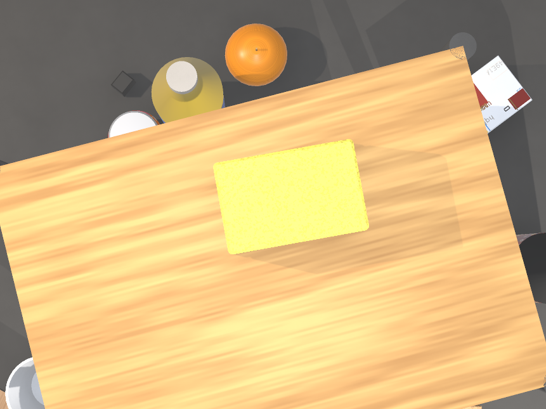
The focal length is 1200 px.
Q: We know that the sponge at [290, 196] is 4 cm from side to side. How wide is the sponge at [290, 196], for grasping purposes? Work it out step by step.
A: Physical size ≈ 4.0 cm (as stated)
There's nothing to calculate: the width is 4.0 cm.
